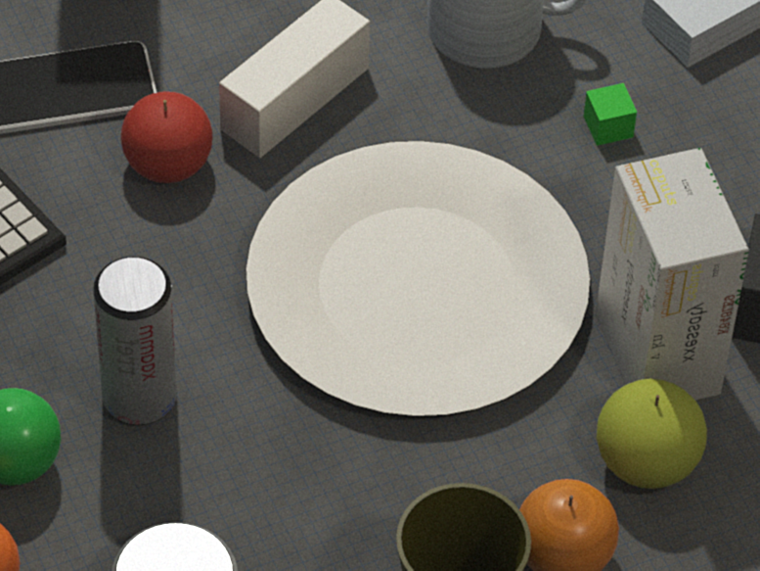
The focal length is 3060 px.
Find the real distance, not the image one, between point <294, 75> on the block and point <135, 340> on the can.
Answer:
0.3 m
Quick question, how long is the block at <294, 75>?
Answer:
0.14 m
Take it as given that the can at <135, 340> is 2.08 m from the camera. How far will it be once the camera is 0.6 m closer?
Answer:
1.48 m
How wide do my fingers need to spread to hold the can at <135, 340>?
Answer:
0.05 m
